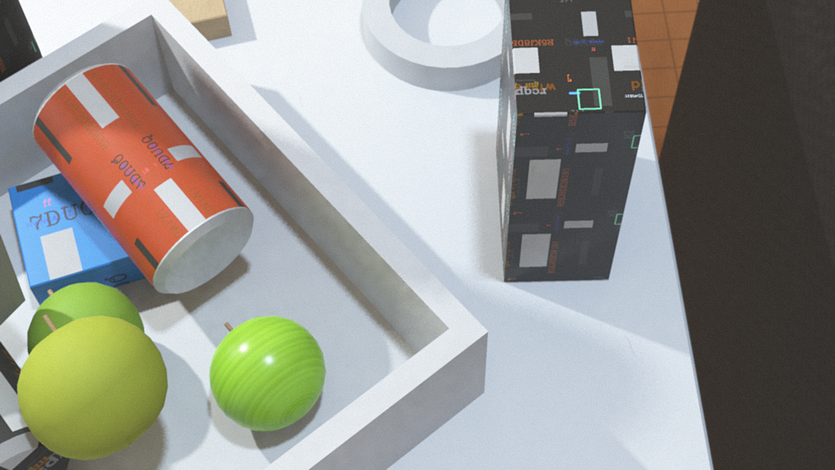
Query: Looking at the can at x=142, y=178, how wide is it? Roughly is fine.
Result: around 0.06 m
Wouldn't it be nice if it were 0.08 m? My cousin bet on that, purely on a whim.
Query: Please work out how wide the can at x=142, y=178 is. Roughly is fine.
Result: around 0.06 m
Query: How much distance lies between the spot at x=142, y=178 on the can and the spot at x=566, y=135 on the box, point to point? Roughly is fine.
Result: around 0.22 m
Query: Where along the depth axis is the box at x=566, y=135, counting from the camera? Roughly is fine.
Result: around 0.61 m
